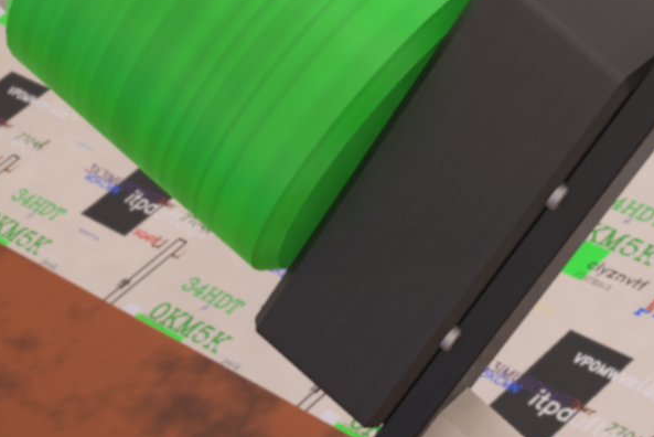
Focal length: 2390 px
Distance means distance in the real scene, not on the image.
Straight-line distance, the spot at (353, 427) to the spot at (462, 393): 135.5 centimetres.
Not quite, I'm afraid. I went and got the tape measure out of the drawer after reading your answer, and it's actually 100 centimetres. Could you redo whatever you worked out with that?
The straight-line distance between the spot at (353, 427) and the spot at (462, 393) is 100 centimetres.
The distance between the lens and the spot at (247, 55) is 26.9 centimetres.
